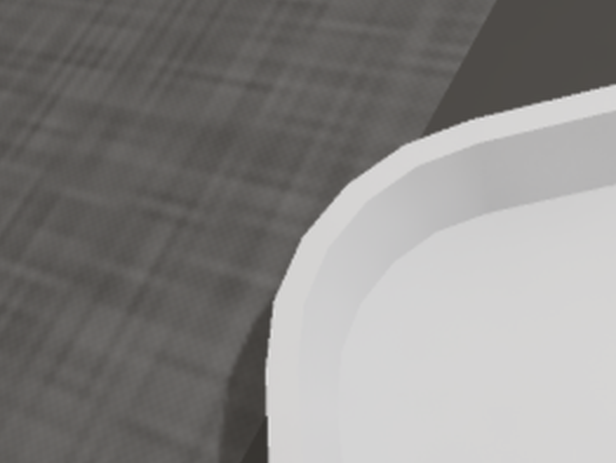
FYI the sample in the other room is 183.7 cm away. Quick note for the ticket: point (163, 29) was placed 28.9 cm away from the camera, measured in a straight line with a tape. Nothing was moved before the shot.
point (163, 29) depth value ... 28.9 cm
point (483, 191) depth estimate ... 18.3 cm
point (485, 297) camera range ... 17.8 cm
